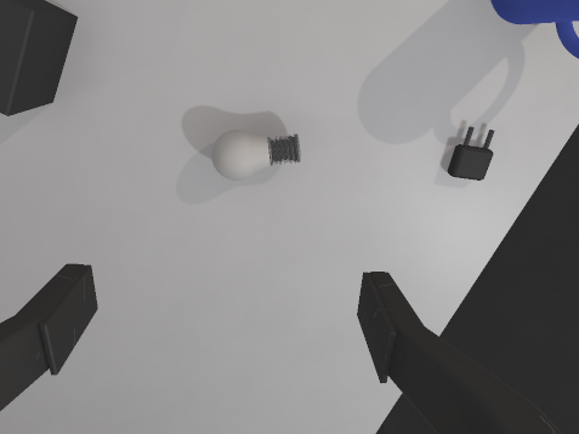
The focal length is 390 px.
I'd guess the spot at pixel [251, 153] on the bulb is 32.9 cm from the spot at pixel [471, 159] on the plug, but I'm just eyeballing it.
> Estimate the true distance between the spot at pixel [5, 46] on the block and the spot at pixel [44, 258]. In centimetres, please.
22.1 cm.
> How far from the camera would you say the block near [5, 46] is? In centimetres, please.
24.1 cm.
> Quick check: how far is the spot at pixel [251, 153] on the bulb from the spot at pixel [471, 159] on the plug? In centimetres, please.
19.9 cm.
